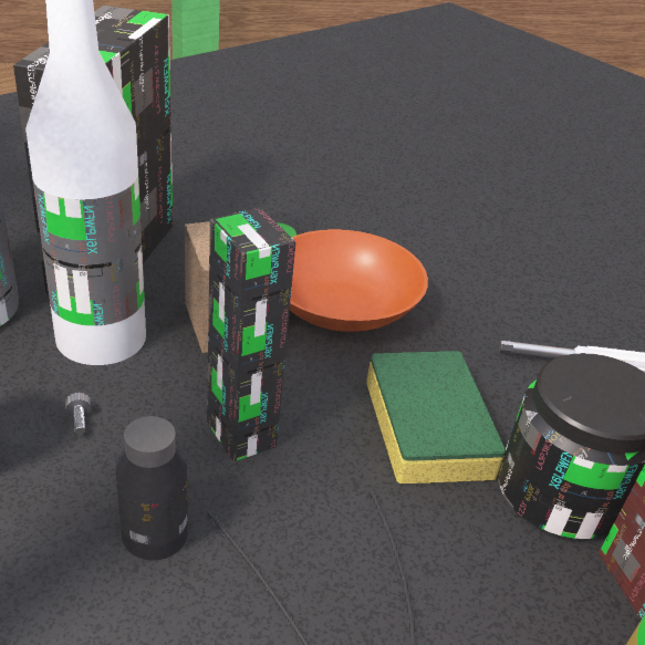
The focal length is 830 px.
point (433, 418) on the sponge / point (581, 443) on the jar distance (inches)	4.5
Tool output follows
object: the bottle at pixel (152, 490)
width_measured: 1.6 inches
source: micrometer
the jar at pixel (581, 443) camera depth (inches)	19.6
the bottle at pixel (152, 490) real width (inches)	1.6
